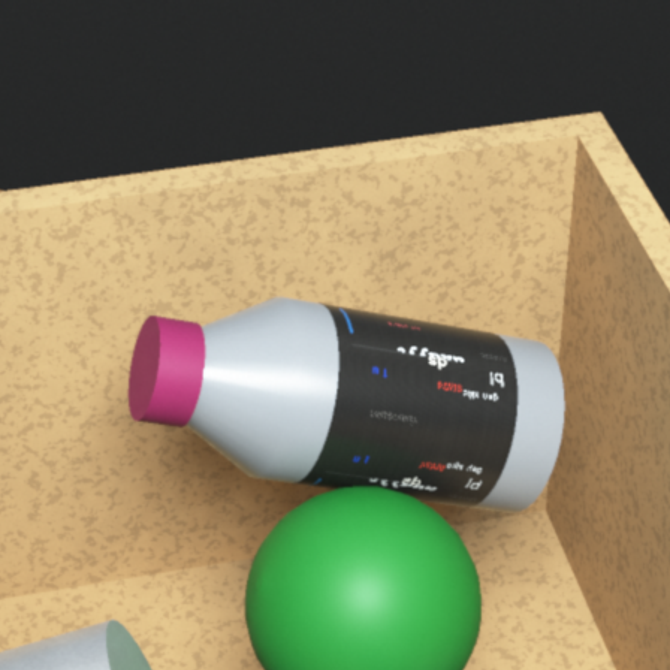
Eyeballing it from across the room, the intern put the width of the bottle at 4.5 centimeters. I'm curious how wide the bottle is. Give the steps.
Depth ≈ 54.0 cm
Edge pixels: (333, 487), (359, 310)
Apparent size = √((359 − 333)² + (487 − 310)²) = 179 px
Focal length ≈ 1900 px
Actual size = depth × apparent size / focal length = 54.0 × 179 / 1900 = 5.1 cm
